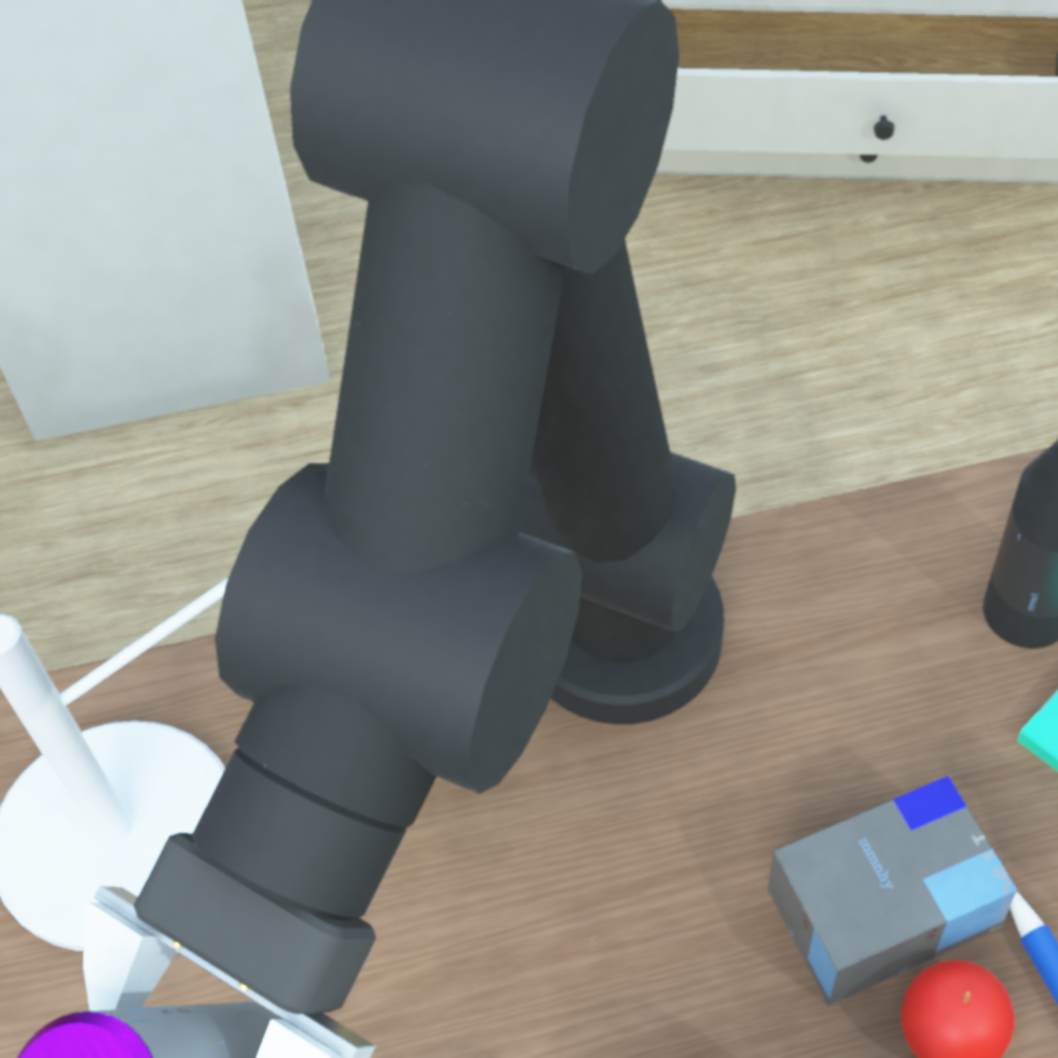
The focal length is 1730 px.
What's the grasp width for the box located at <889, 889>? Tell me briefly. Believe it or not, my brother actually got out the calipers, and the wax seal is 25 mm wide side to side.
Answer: I'd put it at 127 mm.
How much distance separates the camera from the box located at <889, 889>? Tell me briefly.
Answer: The camera is 994 mm from the box located at <889, 889>.
